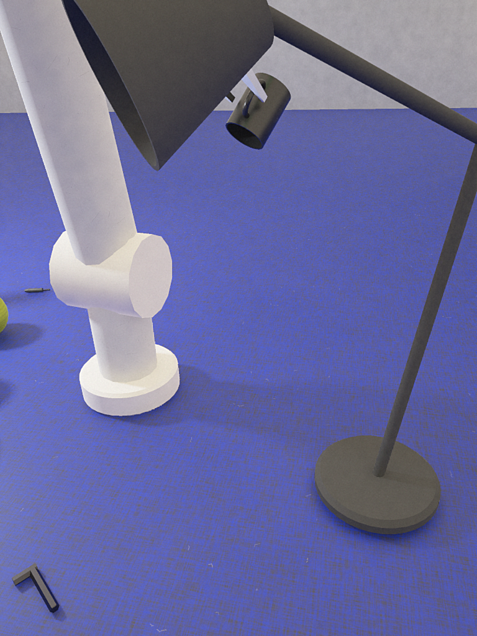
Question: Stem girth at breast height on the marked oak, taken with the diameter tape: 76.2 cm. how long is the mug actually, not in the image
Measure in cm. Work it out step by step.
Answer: Depth: about 94.1 cm
Opposite edges: (240, 142), (276, 78)
Size in the image = sqrt((276 - 240)^2 + (142 - 78)^2) = 73 px
Focal length: about 500 px
True size = depth * size in the image / focal length = 94.1 * 73 / 500 = 13.7 cm
